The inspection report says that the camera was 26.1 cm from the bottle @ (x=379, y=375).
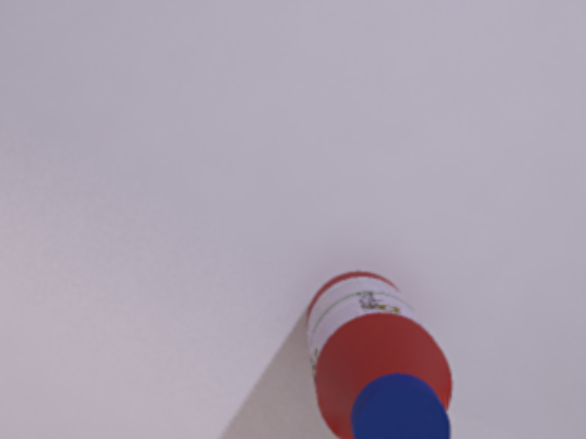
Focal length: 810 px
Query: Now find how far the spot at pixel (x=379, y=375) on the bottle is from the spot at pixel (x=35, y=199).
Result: Roughly 19.1 cm.
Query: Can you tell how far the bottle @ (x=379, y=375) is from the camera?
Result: 26.1 cm.
